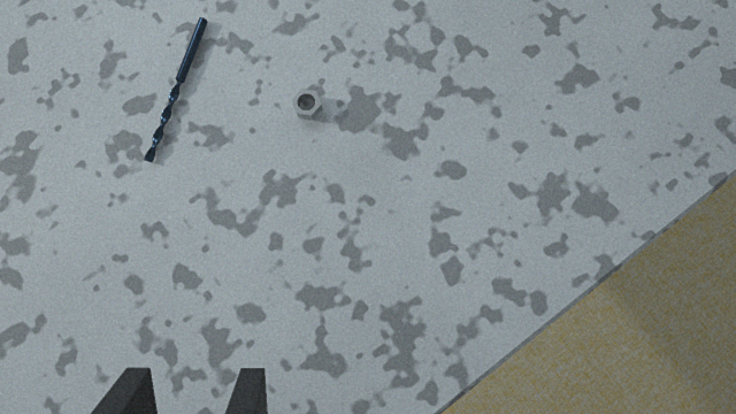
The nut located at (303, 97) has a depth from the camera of 179 mm.
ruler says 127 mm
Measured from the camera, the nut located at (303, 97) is 127 mm away.
